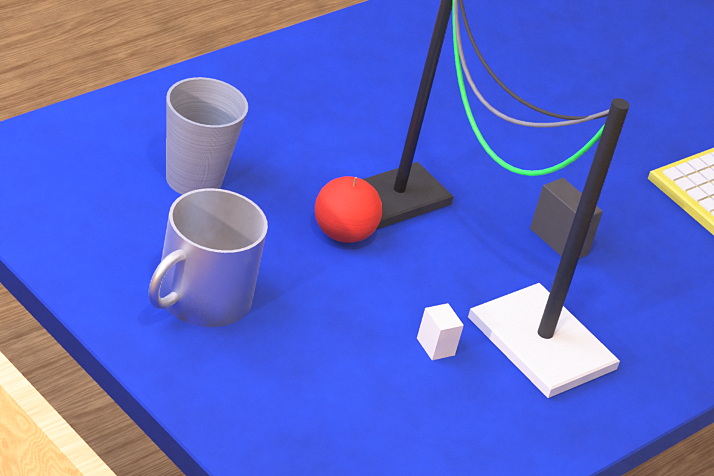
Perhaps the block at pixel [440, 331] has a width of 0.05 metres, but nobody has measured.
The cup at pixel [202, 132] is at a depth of 2.03 metres.
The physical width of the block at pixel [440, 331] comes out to 0.04 metres.
